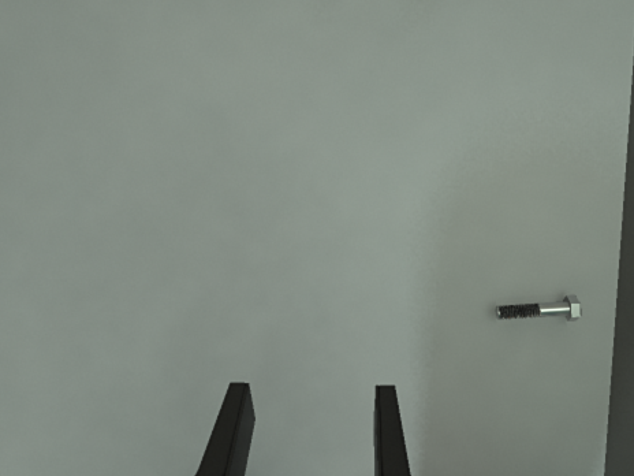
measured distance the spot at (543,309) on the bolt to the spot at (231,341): 13.2 cm
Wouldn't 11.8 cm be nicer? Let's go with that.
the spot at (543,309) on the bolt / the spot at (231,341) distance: 13.2 cm
